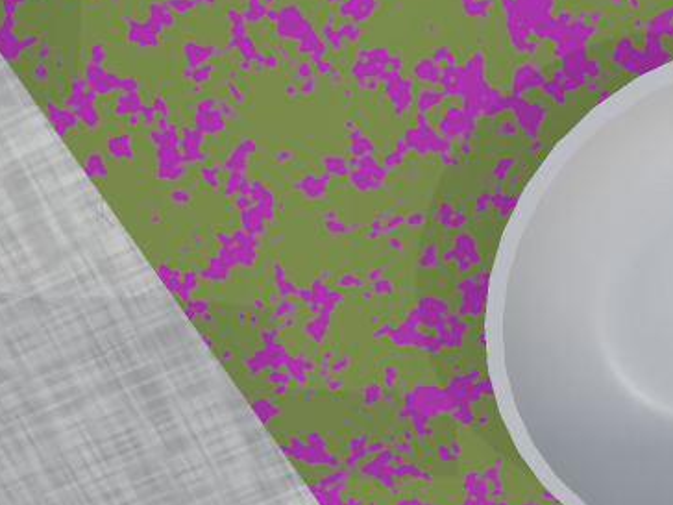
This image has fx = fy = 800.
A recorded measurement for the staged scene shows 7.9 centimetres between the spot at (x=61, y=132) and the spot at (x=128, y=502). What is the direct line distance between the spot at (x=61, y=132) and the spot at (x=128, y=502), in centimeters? 7.9
